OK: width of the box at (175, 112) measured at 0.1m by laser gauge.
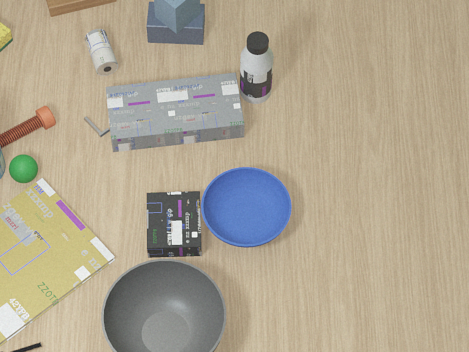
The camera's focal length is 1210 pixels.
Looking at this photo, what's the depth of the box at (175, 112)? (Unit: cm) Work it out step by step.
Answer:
True size ≈ 10.0 cm (your figure)
Opposite edges: (171, 79), (179, 144)
Size in the image = √((179 - 171)² + (144 - 79)²) = 65 px
Distance = focal length × true size / size in the image = 1210 × 10.0 / 65 = 186.2 cm
